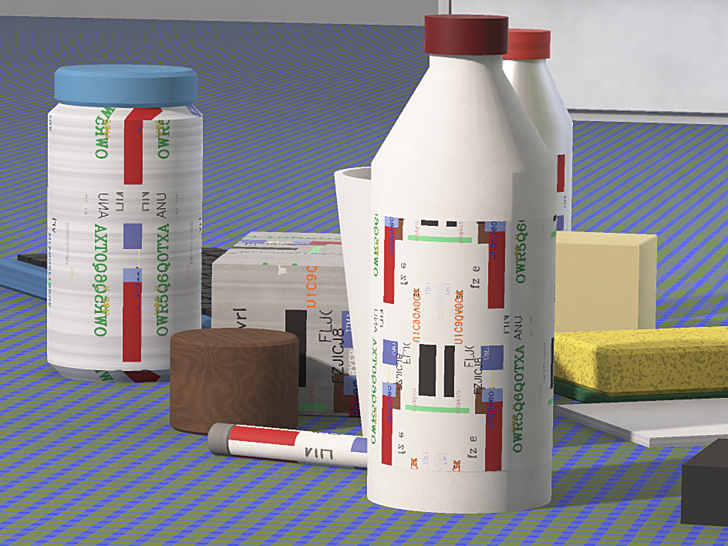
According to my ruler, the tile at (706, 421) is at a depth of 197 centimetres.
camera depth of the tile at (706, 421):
197 centimetres.
